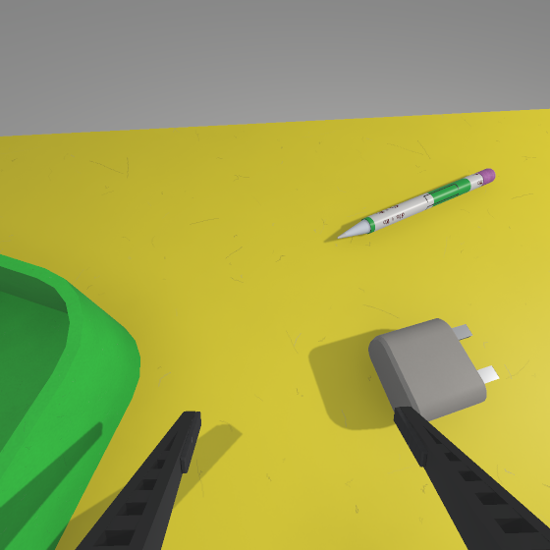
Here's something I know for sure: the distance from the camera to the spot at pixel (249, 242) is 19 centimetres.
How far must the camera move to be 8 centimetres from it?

11 centimetres

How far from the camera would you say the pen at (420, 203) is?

20 centimetres

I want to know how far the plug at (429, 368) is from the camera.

13 centimetres

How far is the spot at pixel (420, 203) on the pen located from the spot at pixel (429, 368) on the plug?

11 centimetres

